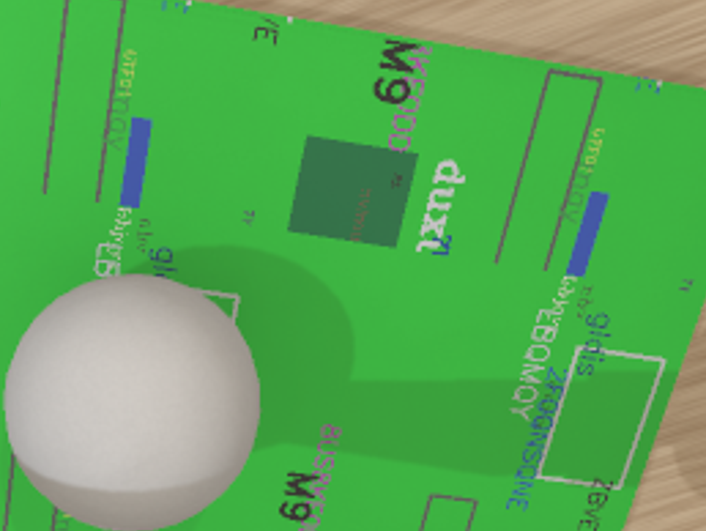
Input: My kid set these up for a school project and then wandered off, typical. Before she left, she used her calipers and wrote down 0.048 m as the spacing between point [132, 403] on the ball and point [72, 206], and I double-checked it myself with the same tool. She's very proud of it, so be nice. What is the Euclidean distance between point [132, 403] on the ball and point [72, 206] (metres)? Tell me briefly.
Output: Straight-line distance, point [132, 403] on the ball to point [72, 206]: 0.048 m.
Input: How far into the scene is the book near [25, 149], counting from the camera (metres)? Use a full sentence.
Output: Along the camera's viewing axis, the book near [25, 149] is 0.147 m out.
